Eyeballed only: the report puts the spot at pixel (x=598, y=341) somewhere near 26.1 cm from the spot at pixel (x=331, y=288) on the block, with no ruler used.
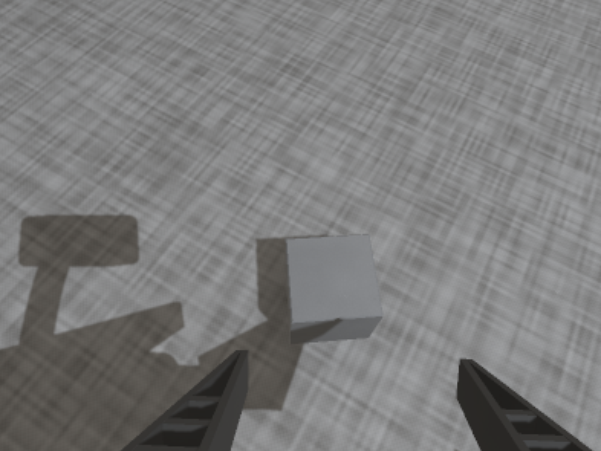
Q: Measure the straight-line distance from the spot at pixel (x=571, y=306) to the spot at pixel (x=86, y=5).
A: 42.5 cm
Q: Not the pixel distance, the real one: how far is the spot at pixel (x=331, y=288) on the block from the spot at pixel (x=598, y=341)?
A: 16.3 cm
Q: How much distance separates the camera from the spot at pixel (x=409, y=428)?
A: 22.4 cm
